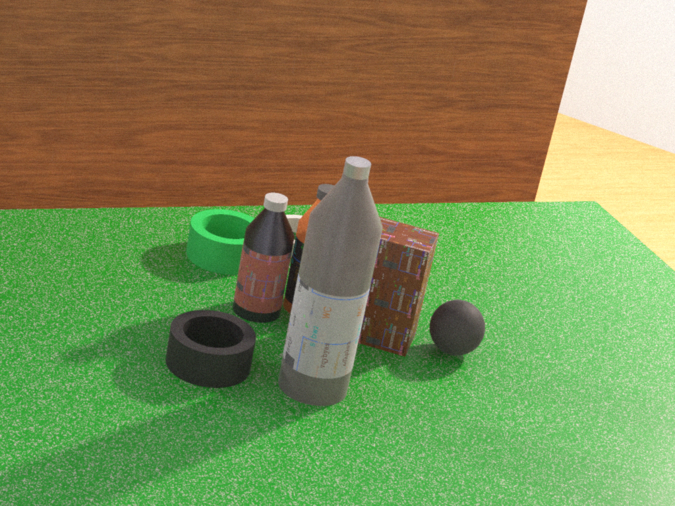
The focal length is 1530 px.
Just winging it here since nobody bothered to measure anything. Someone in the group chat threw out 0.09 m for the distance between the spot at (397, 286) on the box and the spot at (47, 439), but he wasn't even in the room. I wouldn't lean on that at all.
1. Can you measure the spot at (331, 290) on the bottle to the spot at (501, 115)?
about 0.97 m
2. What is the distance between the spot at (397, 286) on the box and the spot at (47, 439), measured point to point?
about 0.51 m
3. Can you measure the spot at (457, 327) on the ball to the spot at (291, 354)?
about 0.26 m
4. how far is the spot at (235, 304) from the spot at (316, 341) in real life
about 0.23 m
